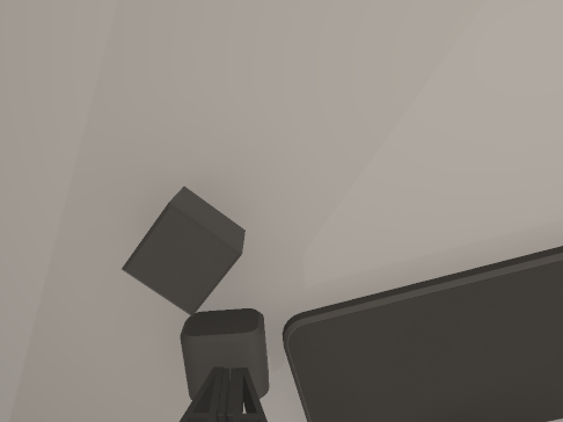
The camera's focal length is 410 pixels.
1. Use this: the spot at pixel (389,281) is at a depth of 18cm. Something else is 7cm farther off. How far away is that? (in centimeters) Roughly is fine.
25cm
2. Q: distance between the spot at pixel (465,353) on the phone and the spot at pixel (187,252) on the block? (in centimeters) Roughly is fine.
13cm
